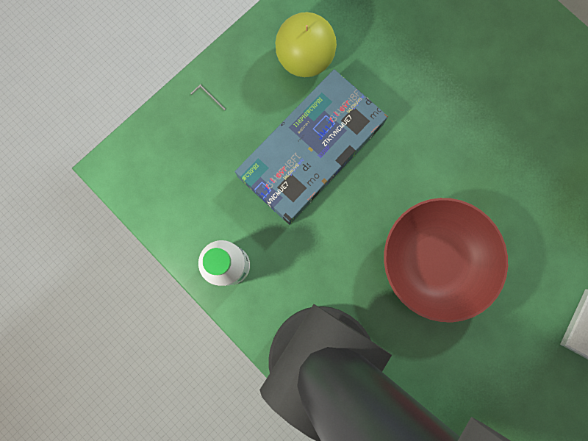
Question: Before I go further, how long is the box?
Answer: Looks like 7.6 in.

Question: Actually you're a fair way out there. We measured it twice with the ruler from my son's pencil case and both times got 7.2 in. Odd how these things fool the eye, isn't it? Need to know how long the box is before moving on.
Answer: The answer is 7.2 in.

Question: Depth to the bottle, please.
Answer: That's 18.9 in.

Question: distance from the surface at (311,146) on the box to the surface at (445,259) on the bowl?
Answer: I get 8.7 in.

